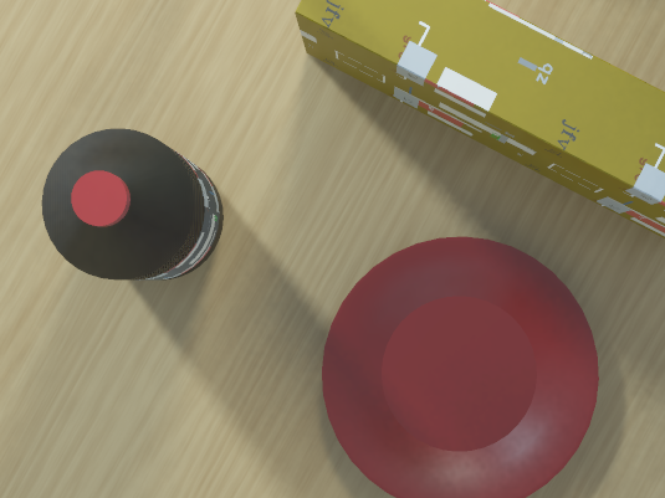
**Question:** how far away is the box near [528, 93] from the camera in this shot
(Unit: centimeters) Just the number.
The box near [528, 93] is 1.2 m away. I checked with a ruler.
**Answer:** 120

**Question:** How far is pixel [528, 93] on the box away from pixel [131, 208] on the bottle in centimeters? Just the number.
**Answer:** 25.5

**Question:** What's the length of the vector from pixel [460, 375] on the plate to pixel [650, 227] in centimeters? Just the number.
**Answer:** 17

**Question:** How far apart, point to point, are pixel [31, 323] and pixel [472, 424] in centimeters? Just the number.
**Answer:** 32.2

